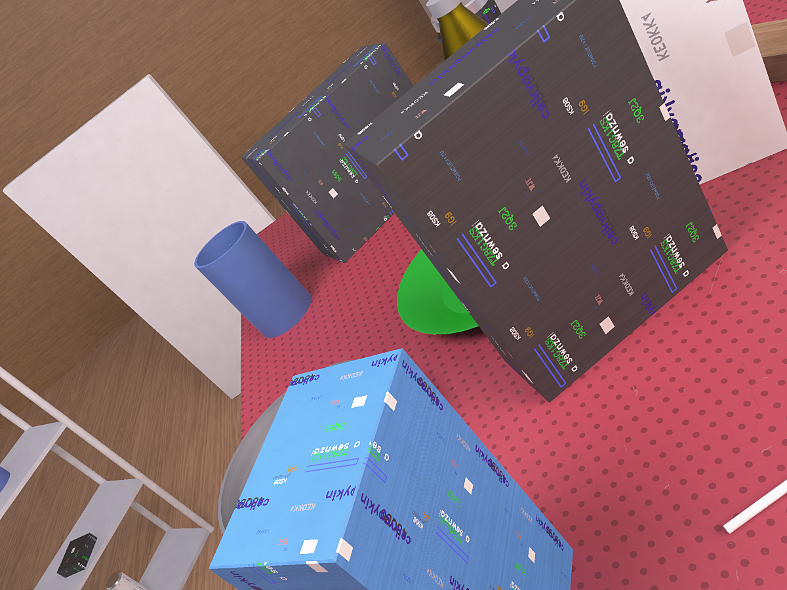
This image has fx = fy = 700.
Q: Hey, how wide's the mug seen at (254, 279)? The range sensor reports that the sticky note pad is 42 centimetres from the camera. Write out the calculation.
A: Depth ≈ 72.4 cm
Endpoints: (231, 303), (277, 258)
Size in the image = √((277 − 231)² + (303 − 258)²) = 64 px
Real size = depth × size in the image ÷ focal length = 72.4 × 64 ÷ 700 = 6.6 cm
